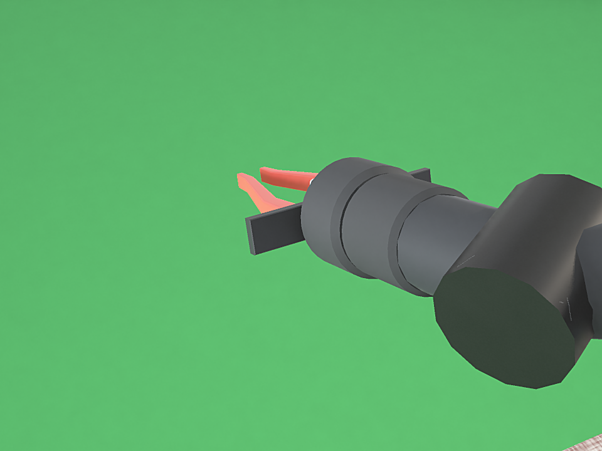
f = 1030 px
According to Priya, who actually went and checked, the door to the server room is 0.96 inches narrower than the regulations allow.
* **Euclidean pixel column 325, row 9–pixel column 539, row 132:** 33.1 inches
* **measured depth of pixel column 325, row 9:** 127.5 inches
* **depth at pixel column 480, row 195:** 102.6 inches
